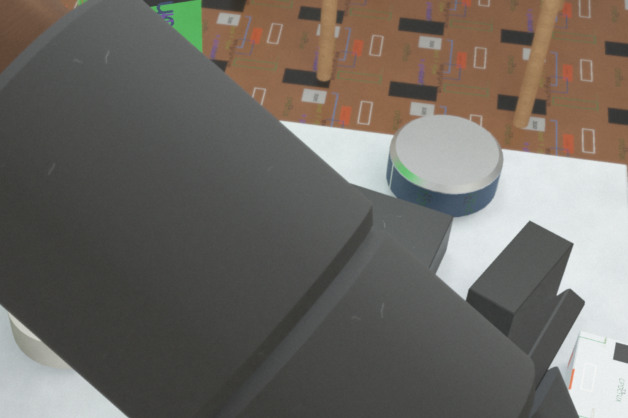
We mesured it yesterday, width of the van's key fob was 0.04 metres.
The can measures 0.08 metres across.
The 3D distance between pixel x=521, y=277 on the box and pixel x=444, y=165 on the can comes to 0.13 metres.
